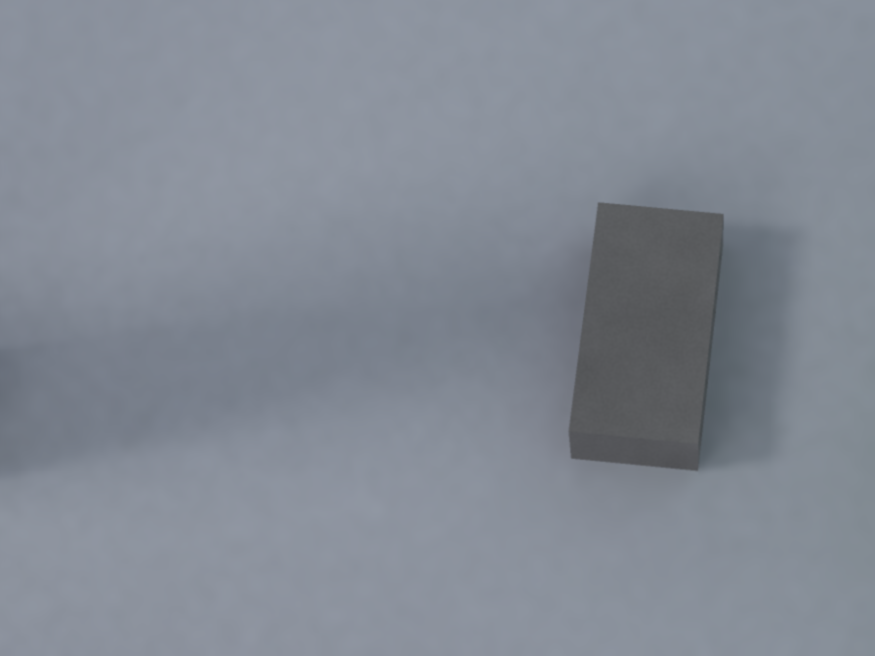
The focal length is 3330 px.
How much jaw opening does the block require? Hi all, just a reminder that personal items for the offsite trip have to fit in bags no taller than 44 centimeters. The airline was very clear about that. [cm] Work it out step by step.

Distance ≈ 87.2 cm
Endpoints: (582, 328), (711, 343)
Size in pixels = √((711 − 582)² + (343 − 328)²) = 130 px
True size = distance × size in pixels / focal length = 87.2 × 130 / 3330 = 3.4 cm
